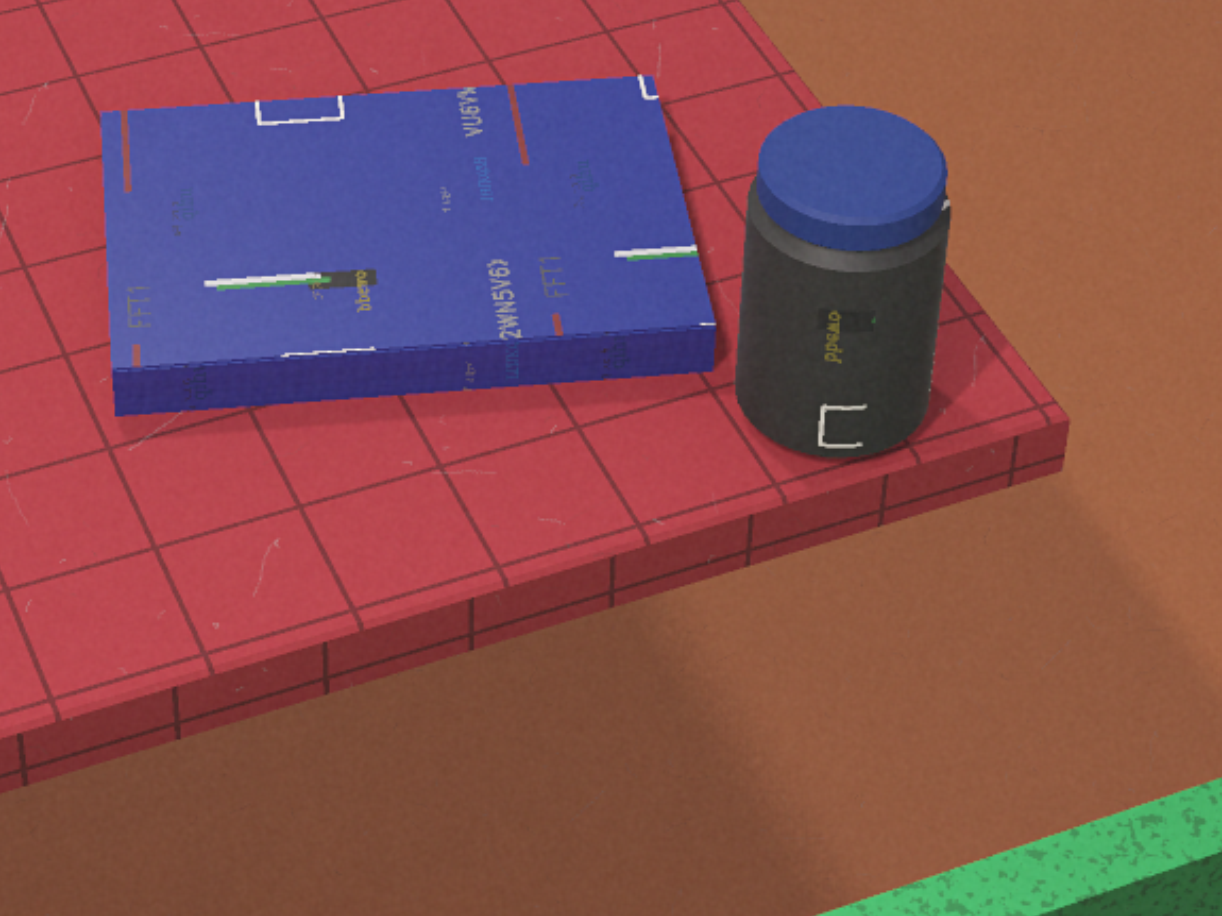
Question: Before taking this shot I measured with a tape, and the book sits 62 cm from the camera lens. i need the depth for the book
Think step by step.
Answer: Depth = 62.0 cm (as stated)
So the depth is 62.0 cm.
